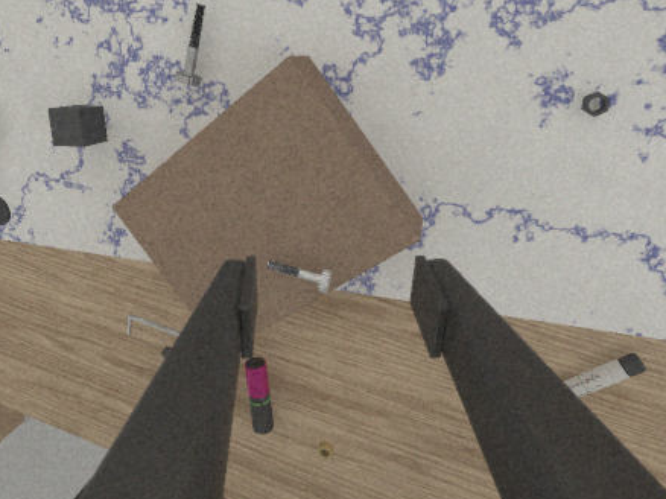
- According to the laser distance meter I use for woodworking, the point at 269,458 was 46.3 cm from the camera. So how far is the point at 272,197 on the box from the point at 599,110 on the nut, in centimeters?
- 20.2 cm
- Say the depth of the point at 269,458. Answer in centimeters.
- 46.3 cm
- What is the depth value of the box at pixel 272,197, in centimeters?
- 31.2 cm
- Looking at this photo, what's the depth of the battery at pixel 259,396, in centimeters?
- 41.6 cm
